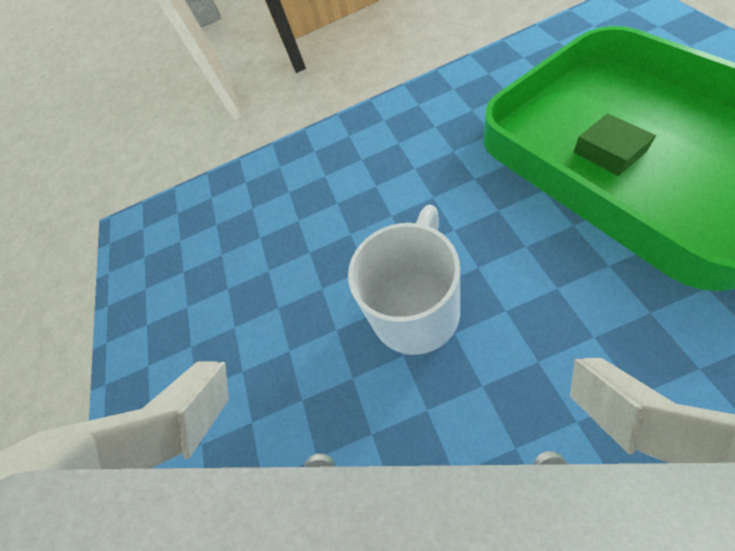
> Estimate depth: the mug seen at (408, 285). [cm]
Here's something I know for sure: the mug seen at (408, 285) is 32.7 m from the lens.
It looks closer to 32.7 cm, so I'd double-check that 32.7 m.
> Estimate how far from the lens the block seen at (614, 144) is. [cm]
32.7 cm
